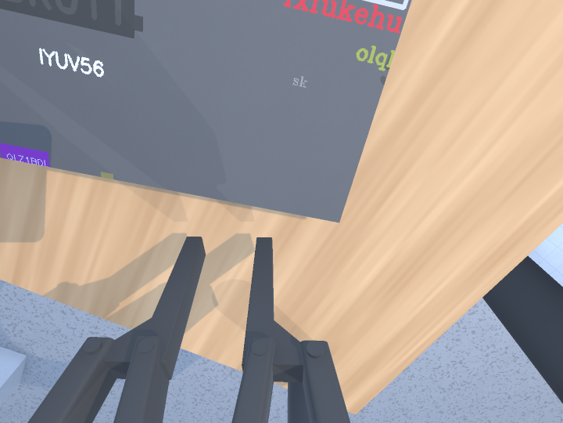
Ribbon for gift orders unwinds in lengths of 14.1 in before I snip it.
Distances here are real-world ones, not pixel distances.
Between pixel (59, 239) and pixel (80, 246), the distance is 0.4 in.
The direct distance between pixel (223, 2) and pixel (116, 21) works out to 1.2 in.
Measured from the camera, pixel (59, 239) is 5.7 in away.
